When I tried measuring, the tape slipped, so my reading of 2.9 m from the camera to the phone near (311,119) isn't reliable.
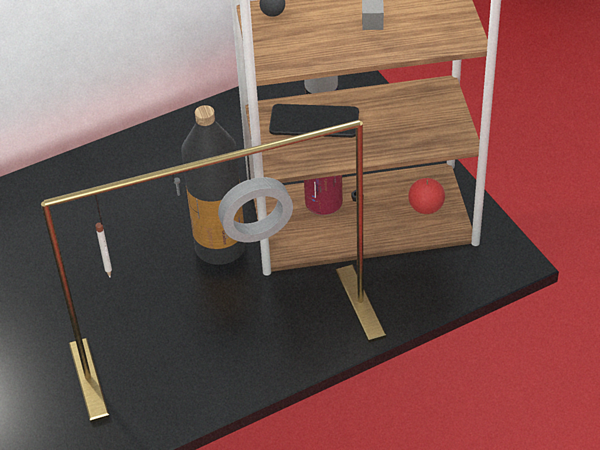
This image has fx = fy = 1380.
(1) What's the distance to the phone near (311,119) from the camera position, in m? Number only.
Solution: 2.2
